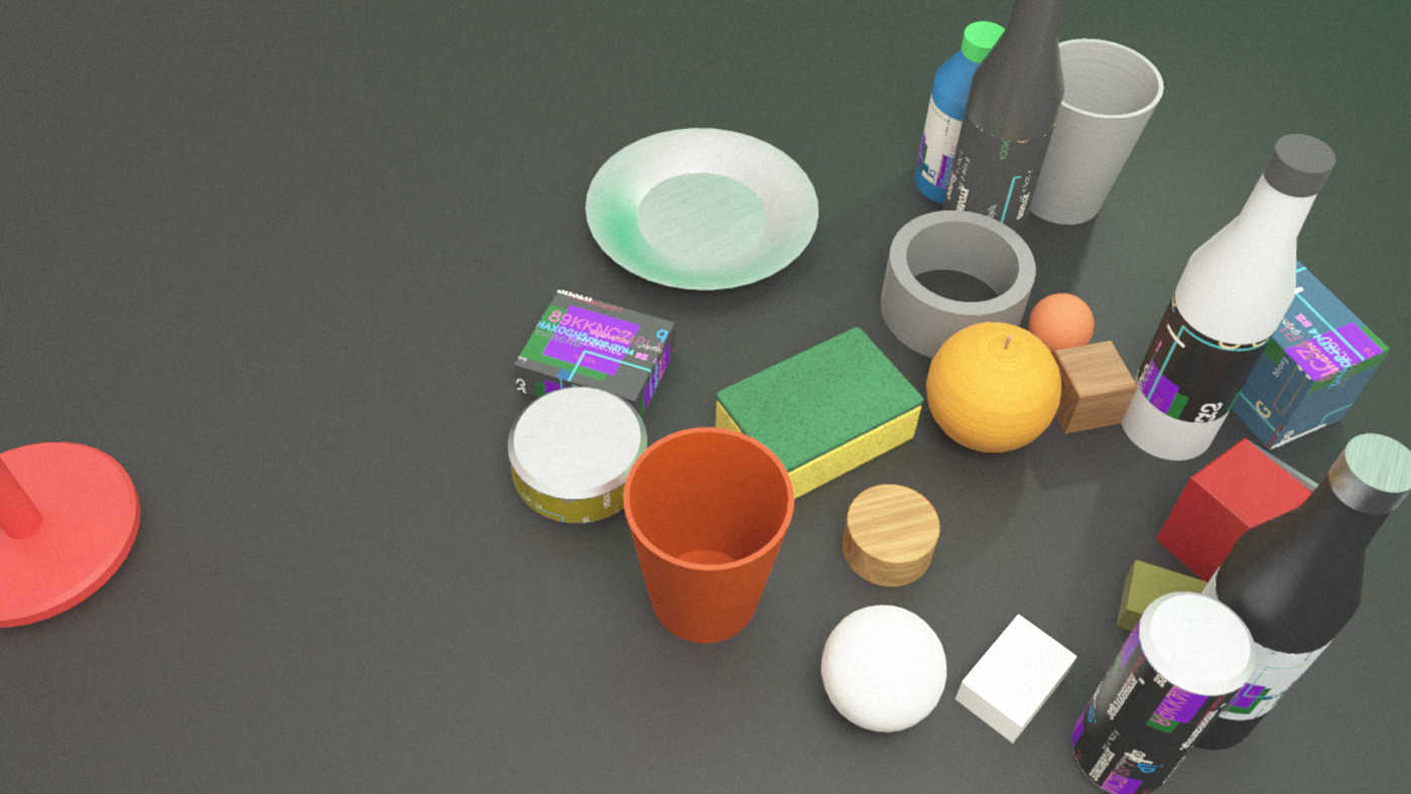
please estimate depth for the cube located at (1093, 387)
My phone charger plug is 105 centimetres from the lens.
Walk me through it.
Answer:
Physical size ≈ 4.5 cm
Opposite edges: (1061, 391), (1132, 379)
Apparent size = √((1132 − 1061)² + (391 − 379)²) = 72 px
Focal length ≈ 1260 px
Distance from the camera = focal length × physical size ÷ apparent size = 1260 × 4.5 ÷ 72 = 78.8 cm
